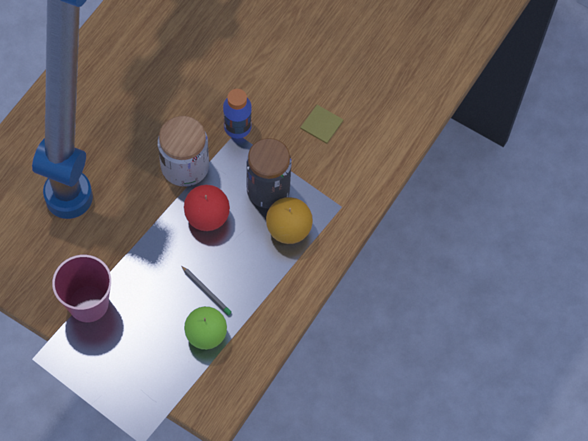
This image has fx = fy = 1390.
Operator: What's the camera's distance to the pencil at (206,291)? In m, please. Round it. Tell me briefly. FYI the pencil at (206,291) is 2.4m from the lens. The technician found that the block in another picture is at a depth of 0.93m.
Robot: 2.4m.
